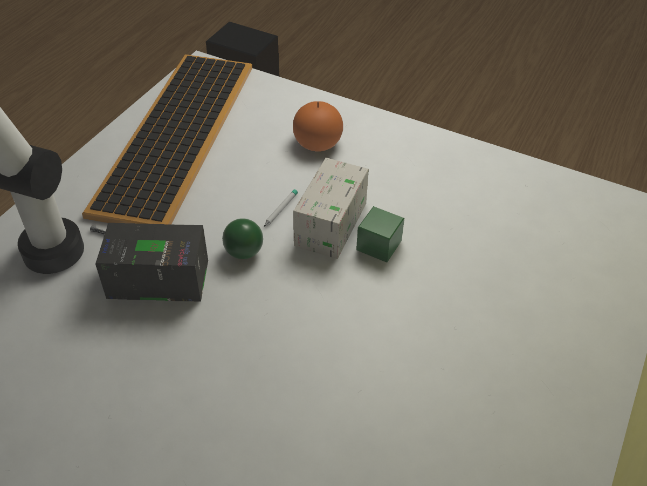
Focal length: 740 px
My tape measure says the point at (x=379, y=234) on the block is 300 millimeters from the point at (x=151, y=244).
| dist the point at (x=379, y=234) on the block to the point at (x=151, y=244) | 300 millimeters. |
